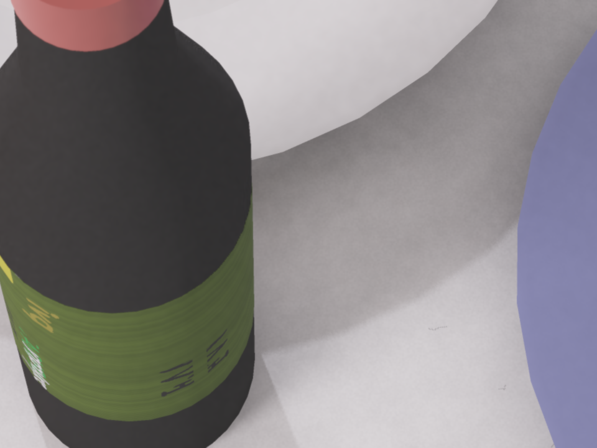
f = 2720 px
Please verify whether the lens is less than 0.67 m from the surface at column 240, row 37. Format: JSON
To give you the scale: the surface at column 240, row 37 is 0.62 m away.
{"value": true}
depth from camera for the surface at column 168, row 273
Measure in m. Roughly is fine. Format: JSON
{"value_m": 0.49}
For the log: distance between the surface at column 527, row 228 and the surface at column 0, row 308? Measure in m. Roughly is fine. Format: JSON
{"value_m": 0.12}
